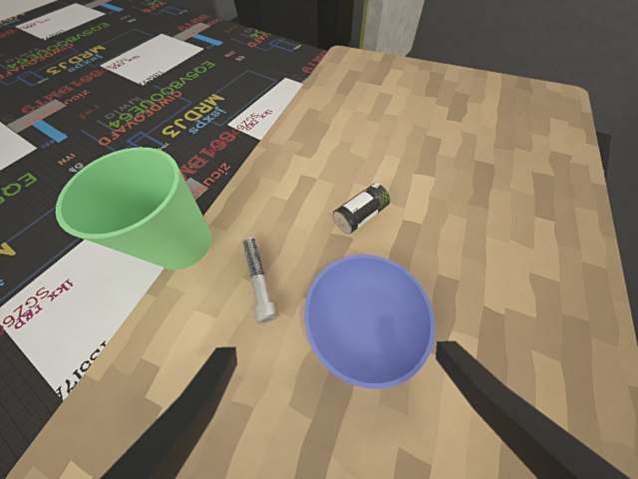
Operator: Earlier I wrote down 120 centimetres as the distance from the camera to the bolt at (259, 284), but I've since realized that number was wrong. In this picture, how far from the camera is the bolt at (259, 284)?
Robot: 19 centimetres
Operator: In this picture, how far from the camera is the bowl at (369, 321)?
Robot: 18.5 centimetres
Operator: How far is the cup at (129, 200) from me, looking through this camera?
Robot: 19.4 centimetres
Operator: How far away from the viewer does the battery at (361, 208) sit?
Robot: 21.1 centimetres
